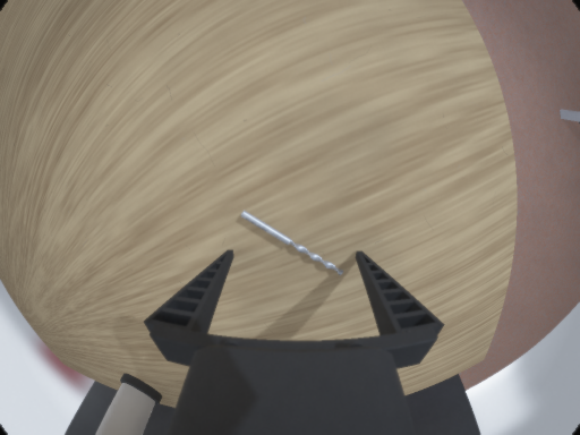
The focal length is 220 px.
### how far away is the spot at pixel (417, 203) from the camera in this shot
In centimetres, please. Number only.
10.4

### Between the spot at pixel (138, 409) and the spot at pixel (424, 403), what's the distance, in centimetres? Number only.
56.4

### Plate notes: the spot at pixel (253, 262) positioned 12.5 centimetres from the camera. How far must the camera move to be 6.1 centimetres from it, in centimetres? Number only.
6.4

